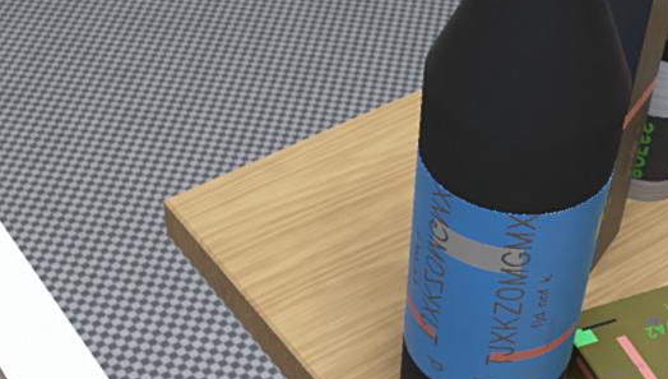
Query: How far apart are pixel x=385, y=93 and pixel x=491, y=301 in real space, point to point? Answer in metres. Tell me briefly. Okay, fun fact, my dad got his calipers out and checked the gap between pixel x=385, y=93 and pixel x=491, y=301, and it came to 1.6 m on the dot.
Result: As the crow flies, pixel x=385, y=93 to pixel x=491, y=301 is 1.6 m.
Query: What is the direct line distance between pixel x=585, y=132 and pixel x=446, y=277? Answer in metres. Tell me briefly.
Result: In the real scene, pixel x=585, y=132 and pixel x=446, y=277 are separated by 0.08 m, point to point.
